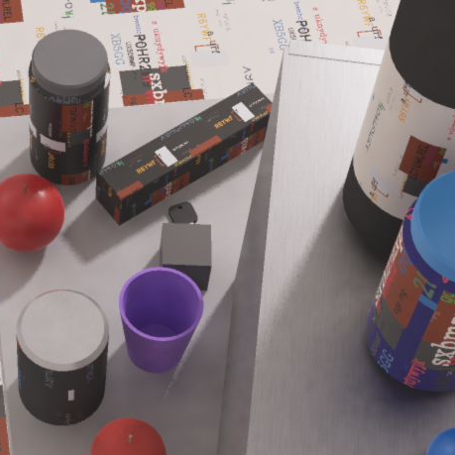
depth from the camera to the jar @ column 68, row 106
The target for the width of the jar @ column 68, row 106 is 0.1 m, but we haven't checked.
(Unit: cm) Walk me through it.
Actual size ≈ 7.0 cm
Opposite edges: (29, 107), (108, 107)
Apparent size = 108 - 29 = 79 px
Focal length ≈ 1450 px
Distance = focal length · actual size / apparent size = 1450 · 7.0 / 79 = 128.5 cm
